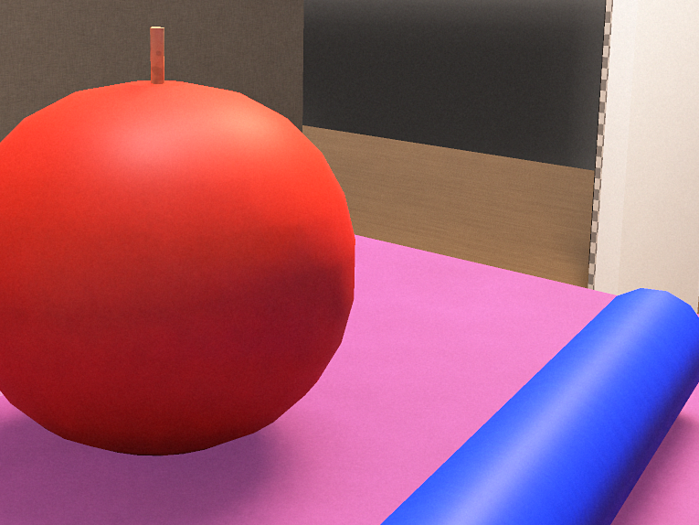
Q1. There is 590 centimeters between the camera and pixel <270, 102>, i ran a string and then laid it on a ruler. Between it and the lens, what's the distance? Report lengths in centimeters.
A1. 590 centimeters

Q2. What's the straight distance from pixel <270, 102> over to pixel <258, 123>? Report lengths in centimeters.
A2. 572.2 centimeters

